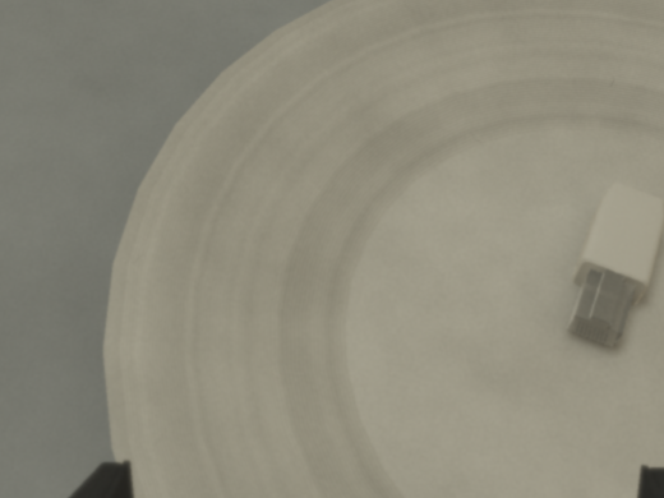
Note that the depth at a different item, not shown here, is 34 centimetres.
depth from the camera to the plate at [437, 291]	22 centimetres
